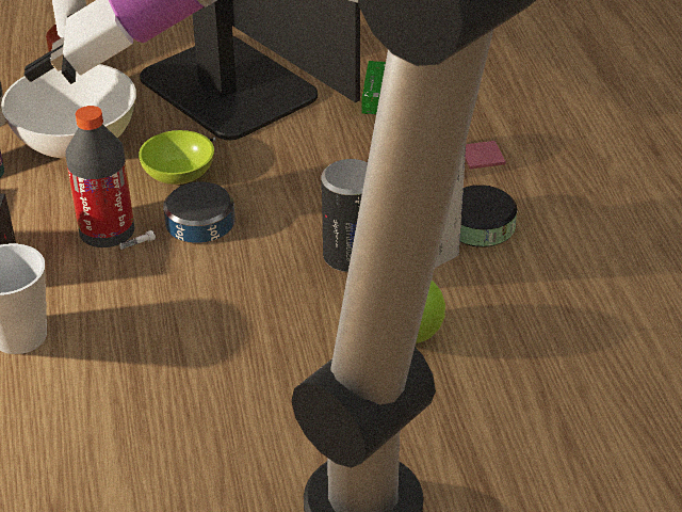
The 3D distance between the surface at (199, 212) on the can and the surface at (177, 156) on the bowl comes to 0.16 m.
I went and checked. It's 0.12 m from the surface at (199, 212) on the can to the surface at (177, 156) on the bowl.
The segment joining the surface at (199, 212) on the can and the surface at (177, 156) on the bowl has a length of 0.12 m.
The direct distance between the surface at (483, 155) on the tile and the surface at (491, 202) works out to 0.1 m.
